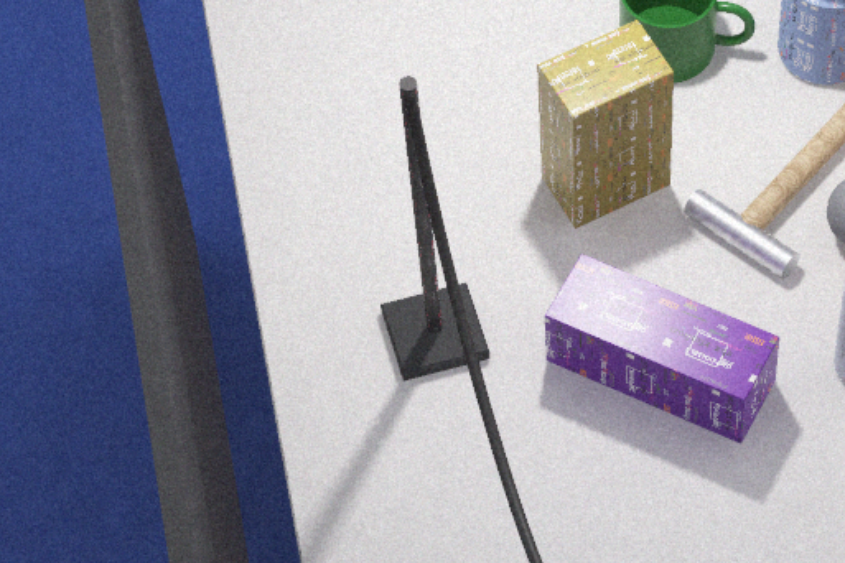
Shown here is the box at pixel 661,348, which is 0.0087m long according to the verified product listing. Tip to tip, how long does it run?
It looks closer to 0.2m, so I'd double-check that 0.0087m.
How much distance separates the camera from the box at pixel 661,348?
Approximately 2.38m
